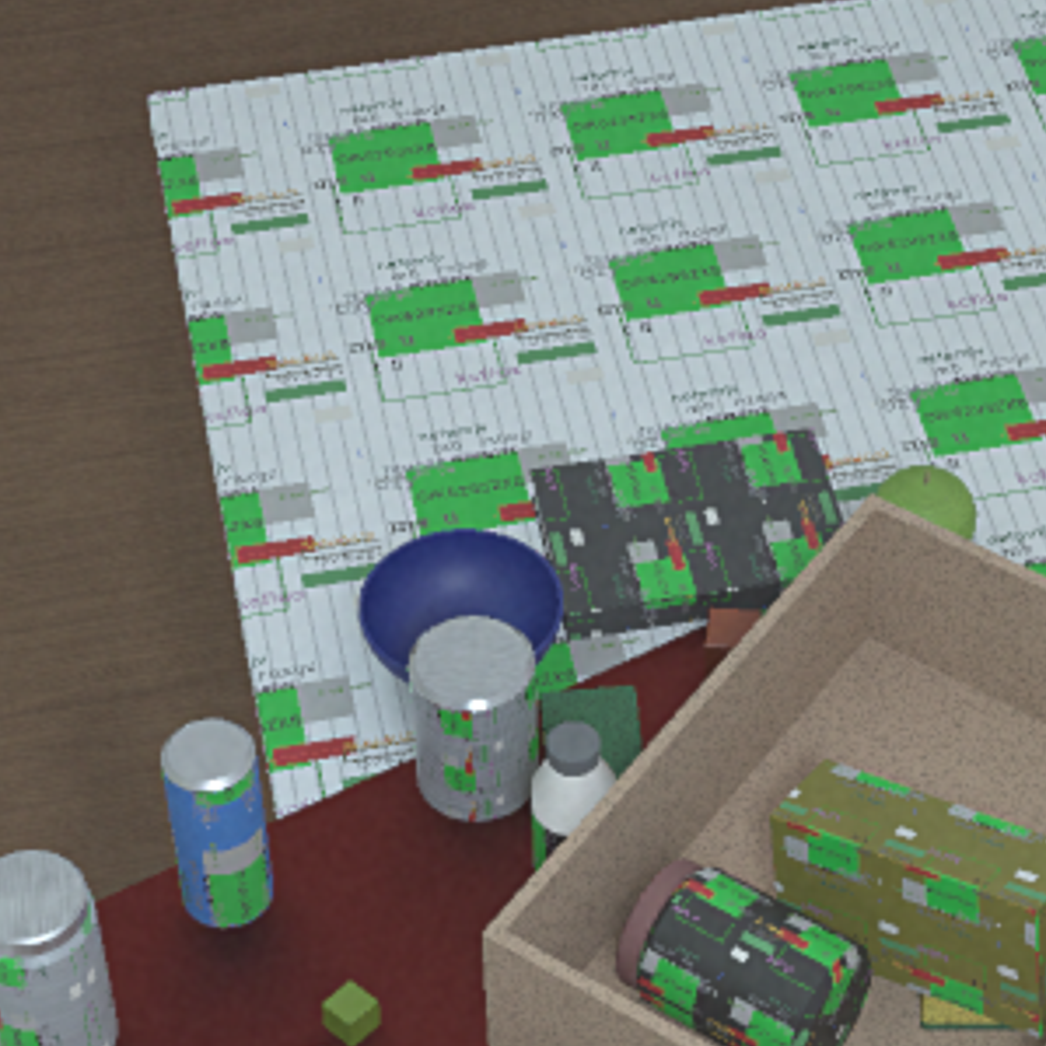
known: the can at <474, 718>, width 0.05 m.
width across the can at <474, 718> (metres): 0.05
